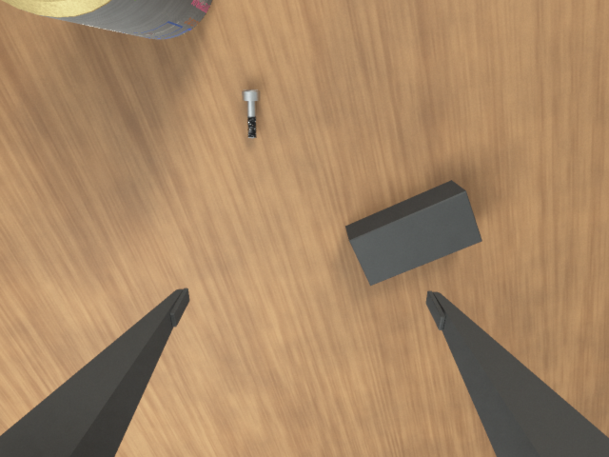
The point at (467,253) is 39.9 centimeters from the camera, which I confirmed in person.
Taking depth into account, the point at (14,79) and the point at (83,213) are 13 centimeters apart.
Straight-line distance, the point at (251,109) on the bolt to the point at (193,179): 9.1 centimeters.
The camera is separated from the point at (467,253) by 39.9 centimeters.
